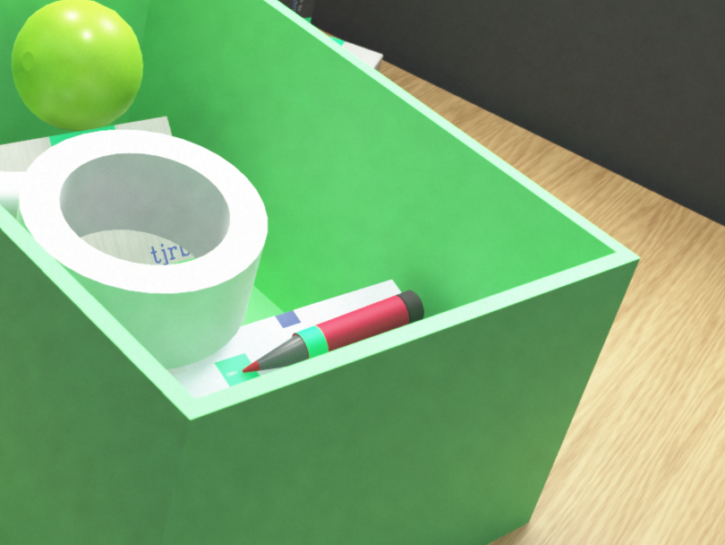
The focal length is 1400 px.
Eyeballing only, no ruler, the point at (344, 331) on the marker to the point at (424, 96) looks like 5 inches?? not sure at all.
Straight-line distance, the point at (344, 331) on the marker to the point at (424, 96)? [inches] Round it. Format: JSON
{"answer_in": 20}
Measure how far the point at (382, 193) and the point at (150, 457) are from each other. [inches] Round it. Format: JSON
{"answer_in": 11}
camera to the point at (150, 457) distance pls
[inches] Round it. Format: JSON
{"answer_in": 20}
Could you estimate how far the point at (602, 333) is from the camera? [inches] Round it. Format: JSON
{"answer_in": 26}
